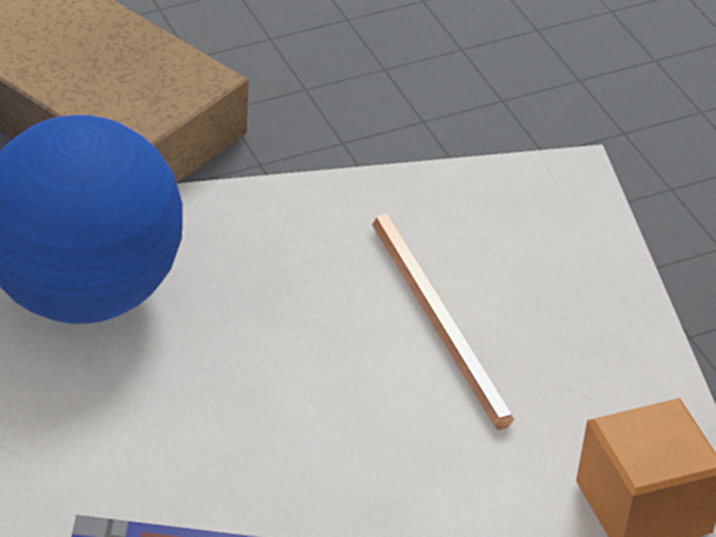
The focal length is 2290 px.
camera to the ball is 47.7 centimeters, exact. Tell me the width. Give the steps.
Depth ~ 47.7 cm (from the question)
Edges: (6, 145), (153, 292)
Span in pixels = sqrt((153 - 6)**2 + (292 - 145)**2) = 208 px
Real span = depth * span in pixels / focal length = 47.7 * 208 / 2290 = 4.3 cm
